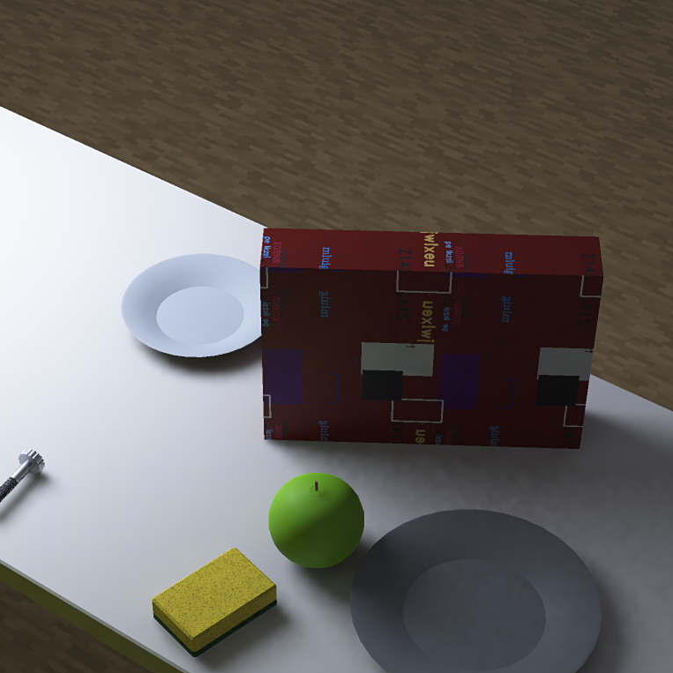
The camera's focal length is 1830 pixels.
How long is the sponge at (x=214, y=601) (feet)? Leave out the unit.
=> 0.3
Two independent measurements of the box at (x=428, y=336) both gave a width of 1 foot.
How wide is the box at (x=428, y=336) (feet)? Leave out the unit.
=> 1
